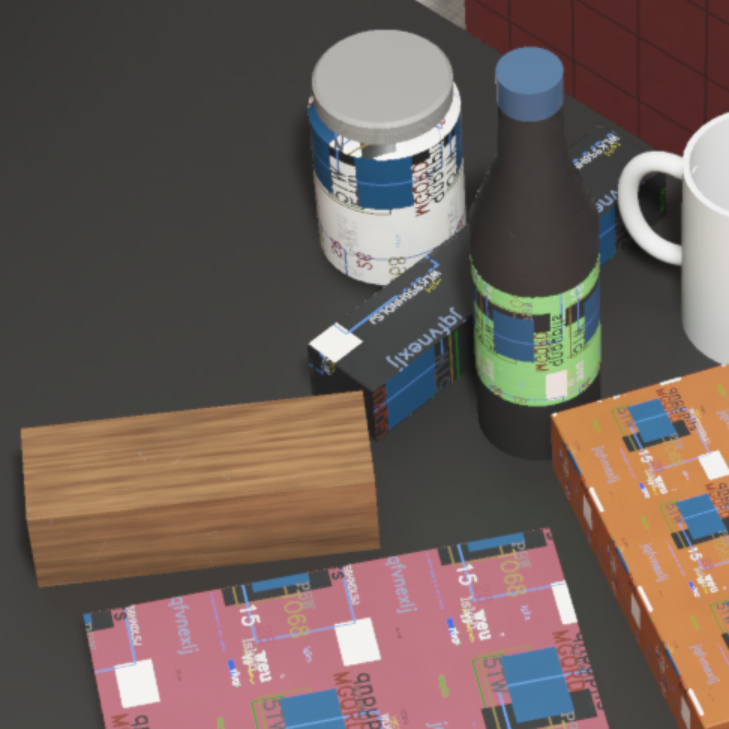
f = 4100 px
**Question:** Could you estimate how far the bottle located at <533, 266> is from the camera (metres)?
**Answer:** Roughly 1.87 m.

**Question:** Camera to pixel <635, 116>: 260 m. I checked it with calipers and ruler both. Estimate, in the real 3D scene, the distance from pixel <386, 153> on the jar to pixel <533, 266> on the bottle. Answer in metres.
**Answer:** I get 0.14 m.

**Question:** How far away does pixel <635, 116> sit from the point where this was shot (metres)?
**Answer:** 260 m can't be right. It looks like about 2.71 m.

